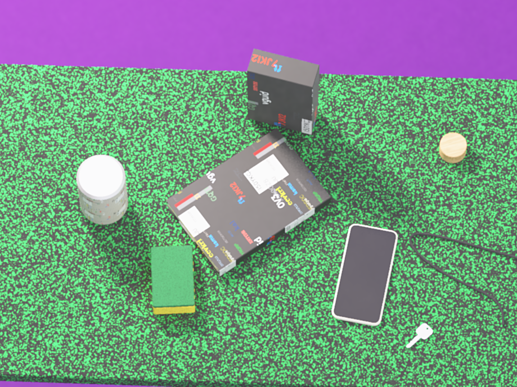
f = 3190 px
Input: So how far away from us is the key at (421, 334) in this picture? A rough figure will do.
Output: About 4.8m.
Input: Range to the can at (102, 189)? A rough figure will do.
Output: About 4.8m.
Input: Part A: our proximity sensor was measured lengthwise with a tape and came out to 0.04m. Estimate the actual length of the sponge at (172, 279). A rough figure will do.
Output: About 0.1m.
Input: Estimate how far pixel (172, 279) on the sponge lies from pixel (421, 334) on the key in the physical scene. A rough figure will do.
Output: About 0.4m.
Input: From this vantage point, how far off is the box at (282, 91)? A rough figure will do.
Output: About 4.8m.
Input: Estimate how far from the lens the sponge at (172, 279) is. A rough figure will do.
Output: About 4.8m.
